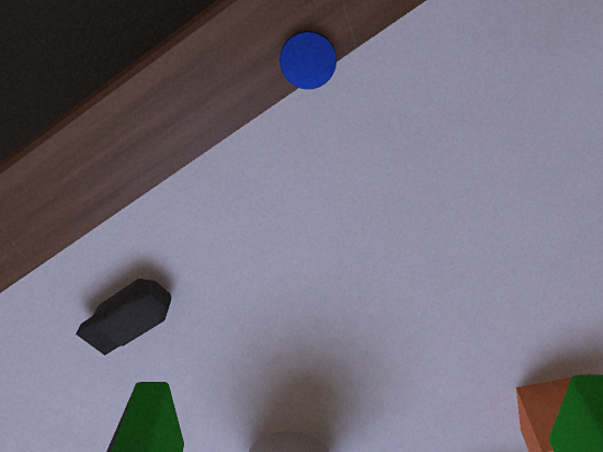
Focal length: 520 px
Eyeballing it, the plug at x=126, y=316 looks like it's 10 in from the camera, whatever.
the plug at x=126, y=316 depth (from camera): 9 in
